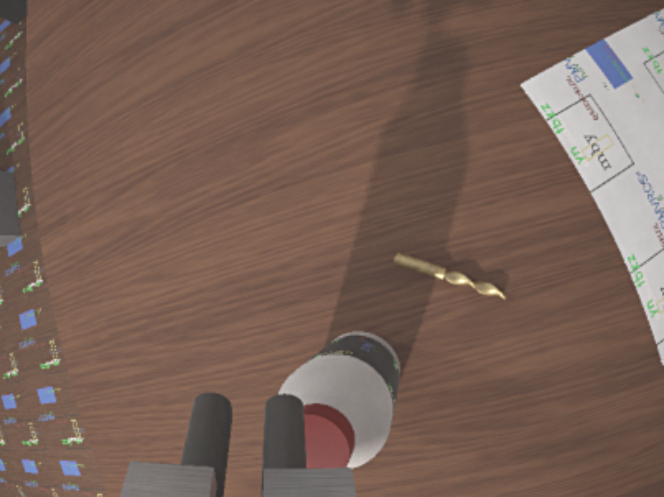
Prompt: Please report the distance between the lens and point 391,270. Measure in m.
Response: 0.259 m

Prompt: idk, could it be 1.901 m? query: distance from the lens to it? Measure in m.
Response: 0.259 m

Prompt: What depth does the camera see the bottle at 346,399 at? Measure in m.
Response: 0.157 m

